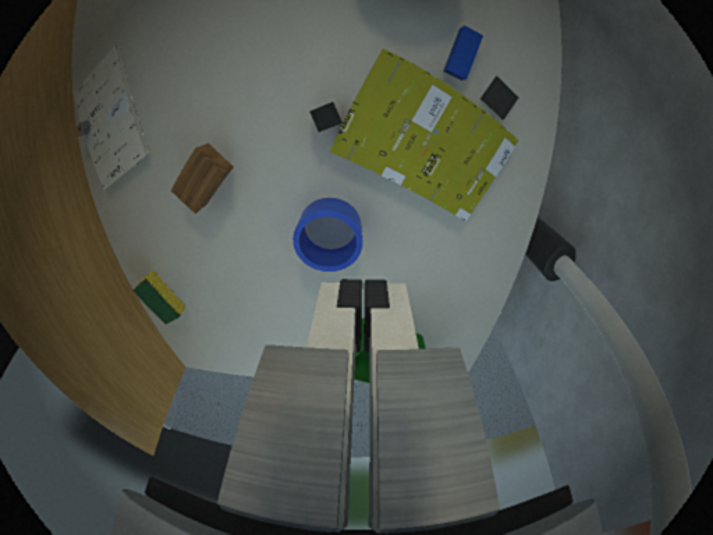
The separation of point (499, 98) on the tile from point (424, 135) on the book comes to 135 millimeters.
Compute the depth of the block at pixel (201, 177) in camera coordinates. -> 288 millimeters
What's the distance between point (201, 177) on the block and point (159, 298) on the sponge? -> 313 millimeters
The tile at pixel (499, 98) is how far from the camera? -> 257 millimeters
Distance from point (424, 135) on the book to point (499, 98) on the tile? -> 135 millimeters
